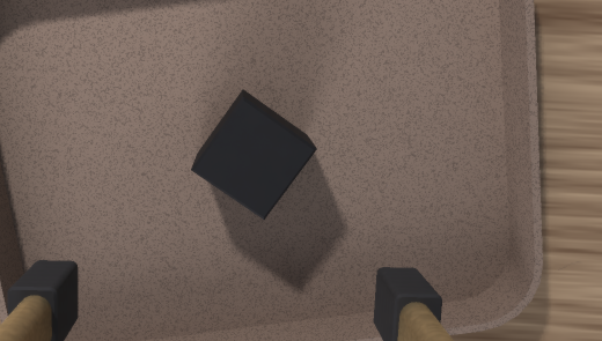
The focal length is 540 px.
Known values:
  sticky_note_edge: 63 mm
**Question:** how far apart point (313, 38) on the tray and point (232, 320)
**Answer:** Approximately 140 mm

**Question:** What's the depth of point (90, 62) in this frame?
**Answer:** Approximately 232 mm

